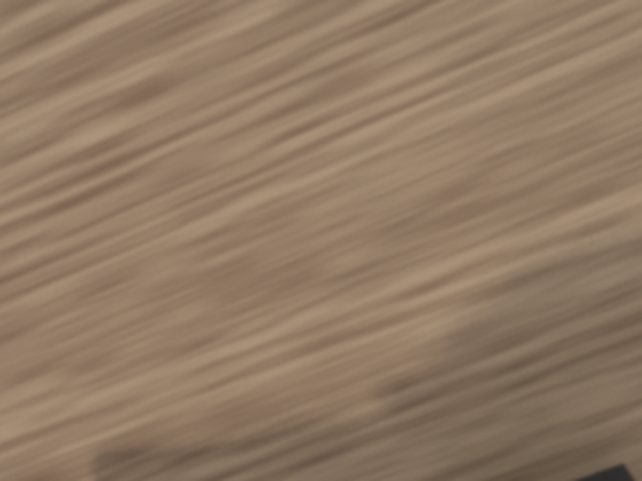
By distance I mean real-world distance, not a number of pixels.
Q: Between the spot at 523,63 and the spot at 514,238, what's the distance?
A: approximately 1.9 centimetres
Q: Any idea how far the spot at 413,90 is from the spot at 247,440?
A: approximately 4.5 centimetres
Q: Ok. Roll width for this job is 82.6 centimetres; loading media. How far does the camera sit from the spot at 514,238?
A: approximately 11.8 centimetres
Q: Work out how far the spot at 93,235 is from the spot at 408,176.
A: approximately 3.5 centimetres
